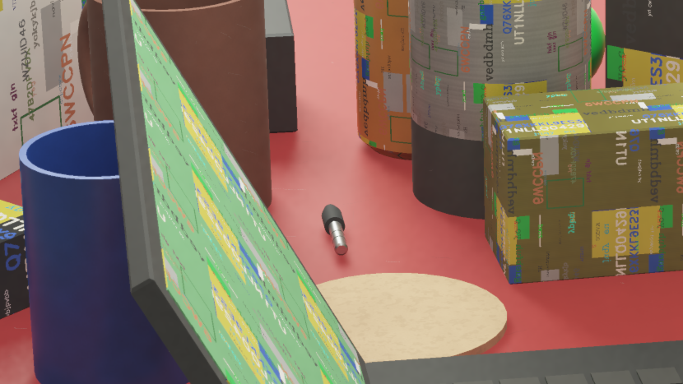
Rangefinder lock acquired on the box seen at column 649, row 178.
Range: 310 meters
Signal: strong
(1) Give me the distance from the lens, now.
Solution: About 1.34 meters, going by the photo. Is 310 meters a typo?
